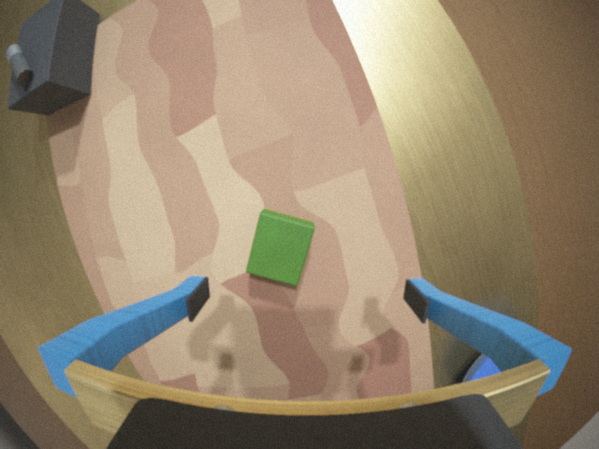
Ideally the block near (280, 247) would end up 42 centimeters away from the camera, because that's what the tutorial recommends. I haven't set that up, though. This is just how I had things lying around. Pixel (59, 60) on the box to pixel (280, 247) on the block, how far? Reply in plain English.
About 22 centimeters, straight-line.

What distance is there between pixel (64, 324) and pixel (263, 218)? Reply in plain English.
That's roughly 26.4 centimeters.

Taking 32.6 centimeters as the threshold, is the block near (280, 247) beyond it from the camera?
No

